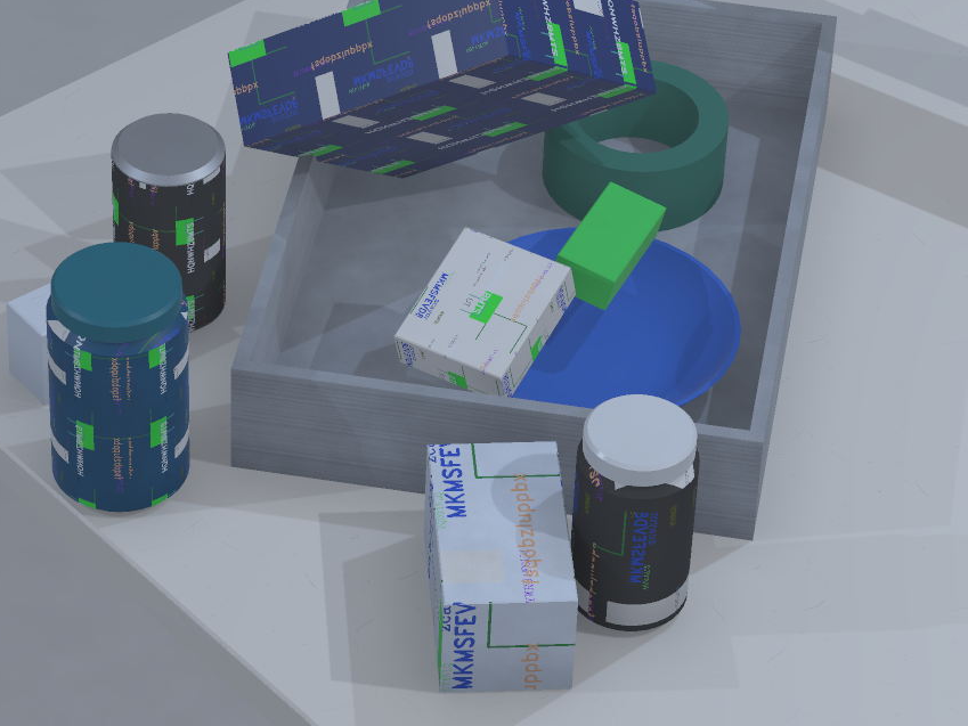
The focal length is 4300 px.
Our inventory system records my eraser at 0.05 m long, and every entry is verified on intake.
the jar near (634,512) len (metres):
0.13
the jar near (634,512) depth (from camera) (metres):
2.3
